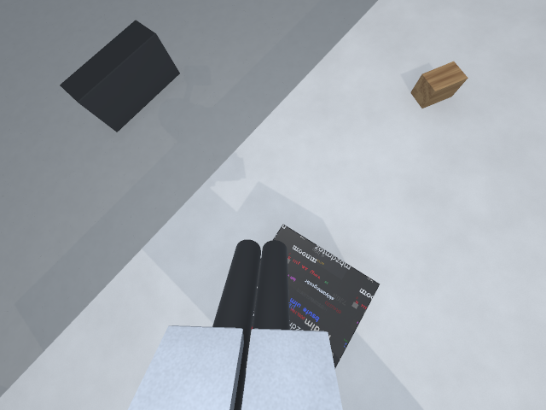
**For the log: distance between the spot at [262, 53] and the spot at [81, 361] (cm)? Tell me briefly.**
155.1 cm or so.

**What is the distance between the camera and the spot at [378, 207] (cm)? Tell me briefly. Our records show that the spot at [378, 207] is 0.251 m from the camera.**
The answer is 25.1 cm.

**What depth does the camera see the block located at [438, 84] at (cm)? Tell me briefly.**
25.2 cm.

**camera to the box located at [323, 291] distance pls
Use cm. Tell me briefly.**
Depth: 16.3 cm.

